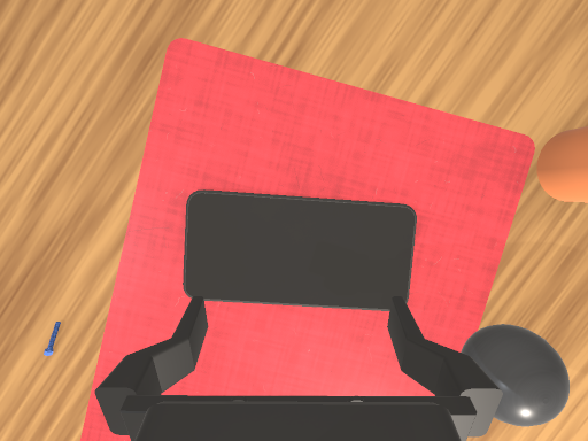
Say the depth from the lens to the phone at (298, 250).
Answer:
Around 22.2 cm.
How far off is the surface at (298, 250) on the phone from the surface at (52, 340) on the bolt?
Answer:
It's about 17.1 cm.
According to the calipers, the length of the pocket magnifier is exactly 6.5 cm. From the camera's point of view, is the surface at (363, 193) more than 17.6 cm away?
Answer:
yes
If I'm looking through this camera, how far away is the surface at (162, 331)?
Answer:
I'd say 23.2 cm.
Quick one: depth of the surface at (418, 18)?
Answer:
21.9 cm or so.
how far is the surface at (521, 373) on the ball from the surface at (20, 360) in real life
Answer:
~30.8 cm
